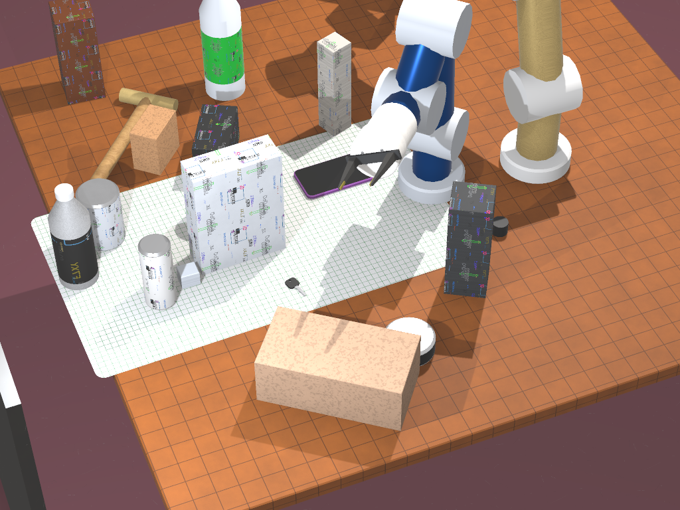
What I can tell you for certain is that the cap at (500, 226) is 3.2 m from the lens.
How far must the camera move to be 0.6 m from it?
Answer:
It works out to 2.6 m.
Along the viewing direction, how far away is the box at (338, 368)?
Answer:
Depth: 2.8 m.
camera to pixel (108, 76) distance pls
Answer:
3.6 m.
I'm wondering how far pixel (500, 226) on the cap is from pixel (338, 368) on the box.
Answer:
It comes to 0.5 m.
